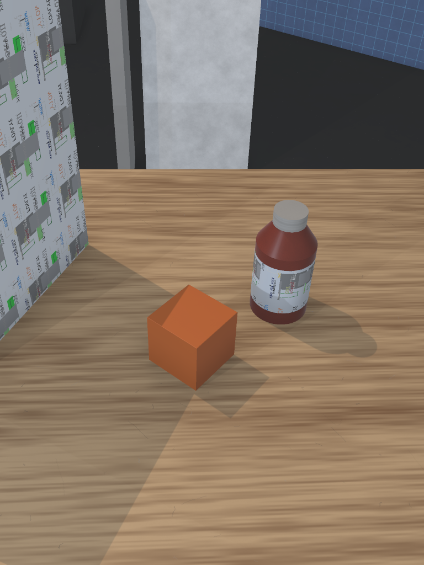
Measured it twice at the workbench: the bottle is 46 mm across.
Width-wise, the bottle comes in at 46 mm.
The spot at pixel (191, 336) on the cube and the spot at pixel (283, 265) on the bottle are 90 mm apart.
